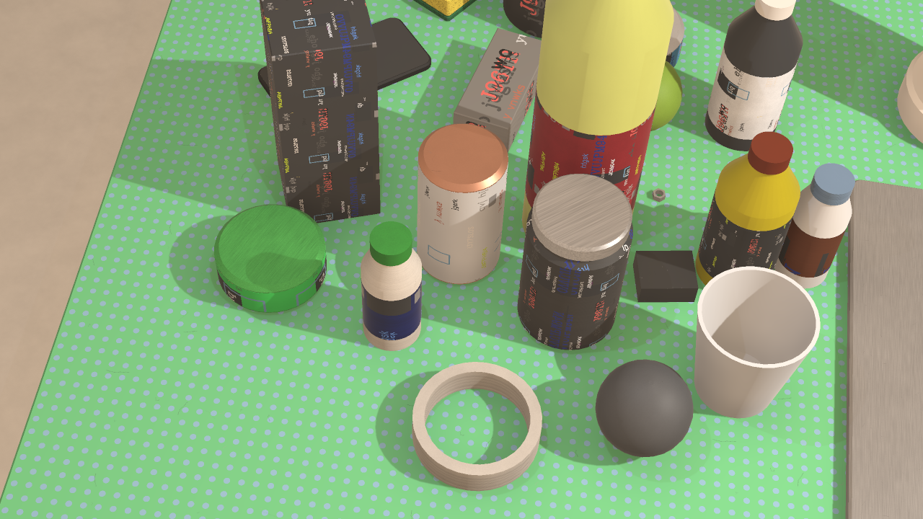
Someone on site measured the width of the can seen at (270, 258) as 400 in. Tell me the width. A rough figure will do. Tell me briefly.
It looks closer to 3 in, so I'd double-check that 400 in.
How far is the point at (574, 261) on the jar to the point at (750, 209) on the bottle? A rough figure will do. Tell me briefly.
Roughly 6 in.
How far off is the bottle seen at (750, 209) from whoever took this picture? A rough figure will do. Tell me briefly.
The camera is 40 in from the bottle seen at (750, 209).
